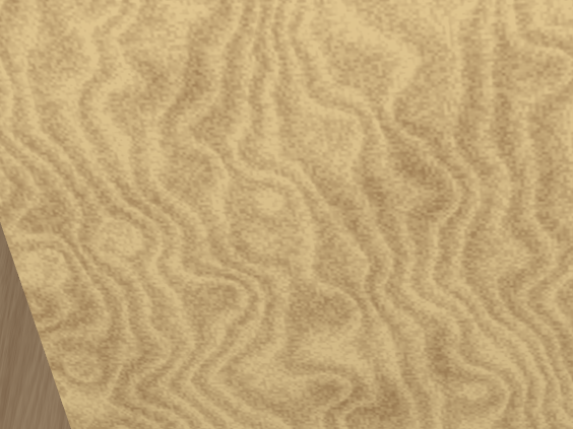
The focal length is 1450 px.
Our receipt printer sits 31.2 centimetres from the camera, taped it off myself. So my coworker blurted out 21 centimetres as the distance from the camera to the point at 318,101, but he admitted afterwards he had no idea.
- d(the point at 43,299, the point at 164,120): 3.3 centimetres
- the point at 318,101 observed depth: 15.6 centimetres
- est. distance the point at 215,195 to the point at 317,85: 2 centimetres
